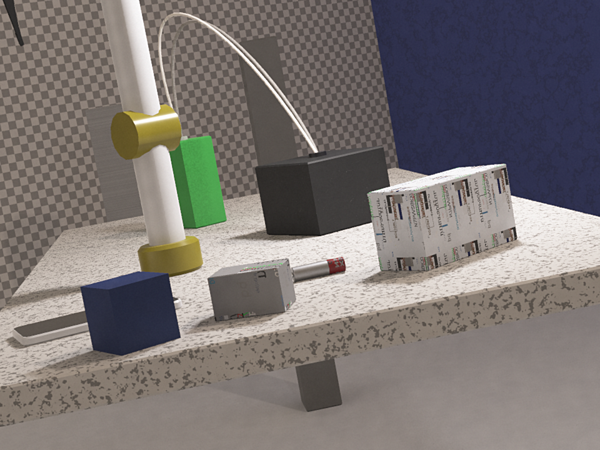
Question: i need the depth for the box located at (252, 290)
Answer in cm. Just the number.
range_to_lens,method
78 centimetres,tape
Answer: 78

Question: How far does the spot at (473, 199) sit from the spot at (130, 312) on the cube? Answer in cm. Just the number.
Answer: 28.2

